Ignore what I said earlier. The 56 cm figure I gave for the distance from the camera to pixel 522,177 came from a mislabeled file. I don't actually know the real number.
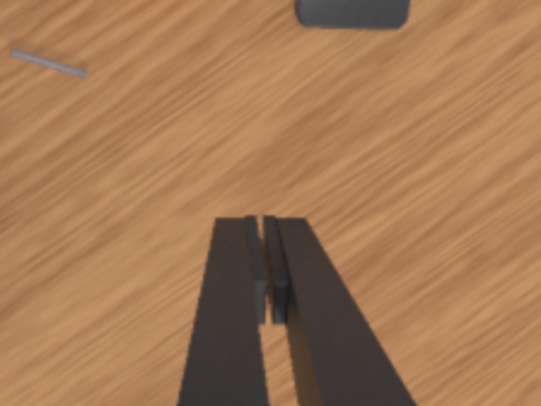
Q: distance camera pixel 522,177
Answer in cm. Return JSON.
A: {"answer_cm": 46.9}
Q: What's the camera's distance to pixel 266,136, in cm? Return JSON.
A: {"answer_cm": 41.2}
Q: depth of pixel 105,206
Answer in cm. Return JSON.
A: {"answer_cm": 39.8}
